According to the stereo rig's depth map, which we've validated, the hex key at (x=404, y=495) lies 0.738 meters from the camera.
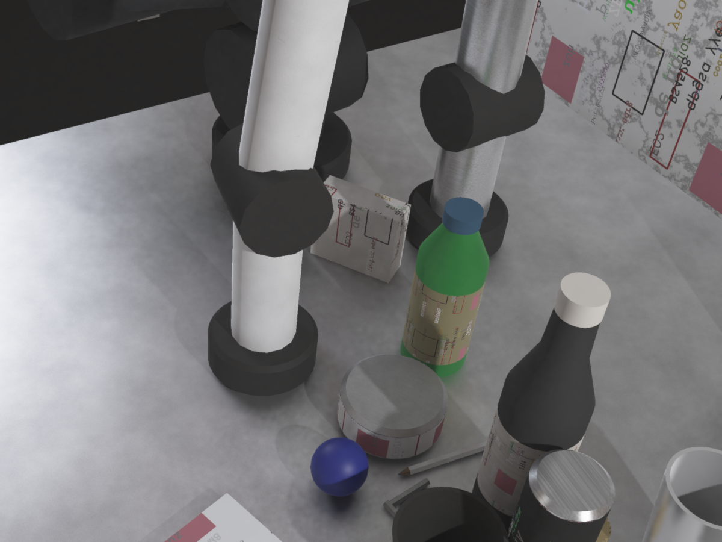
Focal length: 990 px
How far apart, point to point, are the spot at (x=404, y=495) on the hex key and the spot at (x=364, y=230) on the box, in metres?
The vector from the spot at (x=404, y=495) on the hex key to the spot at (x=364, y=230) on the box has a length of 0.257 meters.
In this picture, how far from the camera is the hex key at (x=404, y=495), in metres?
The range from the camera to the hex key at (x=404, y=495) is 0.738 meters.
